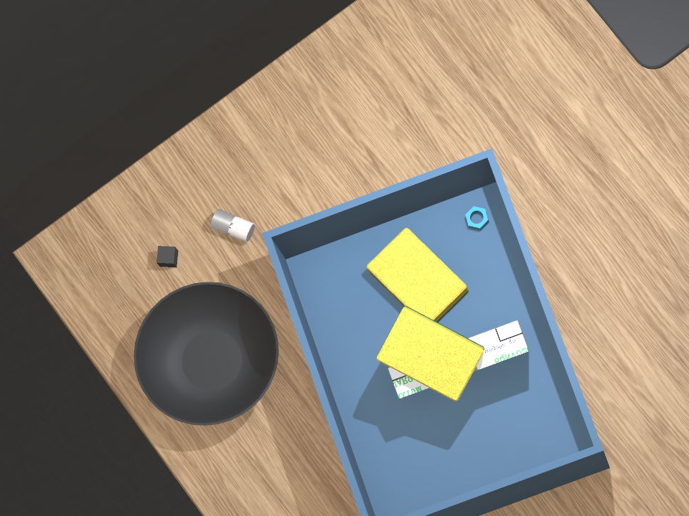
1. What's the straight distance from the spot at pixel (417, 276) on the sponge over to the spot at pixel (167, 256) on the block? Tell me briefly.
It comes to 1 foot.
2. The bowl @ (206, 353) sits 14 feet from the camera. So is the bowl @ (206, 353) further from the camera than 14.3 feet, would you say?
nope
